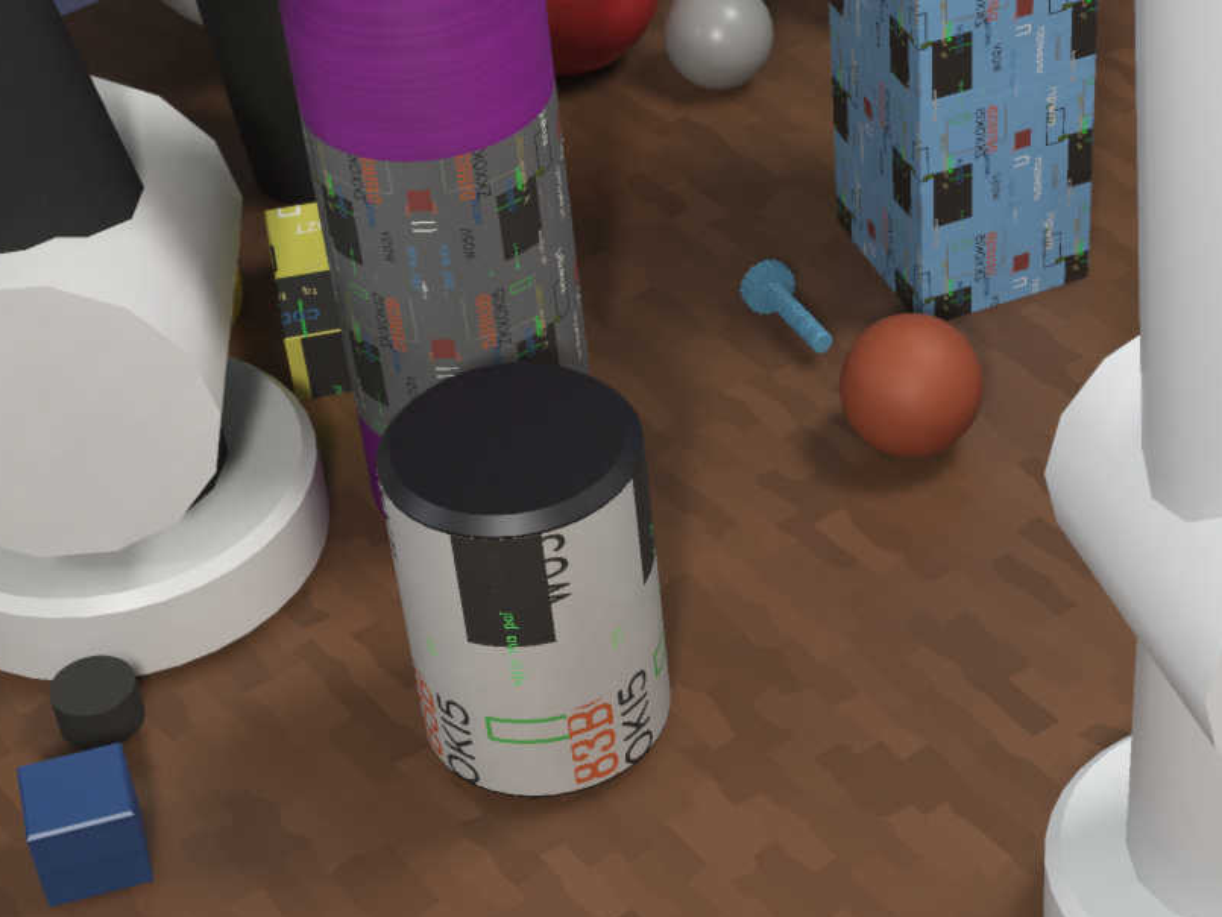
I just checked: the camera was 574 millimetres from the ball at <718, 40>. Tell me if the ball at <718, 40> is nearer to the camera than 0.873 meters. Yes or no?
yes
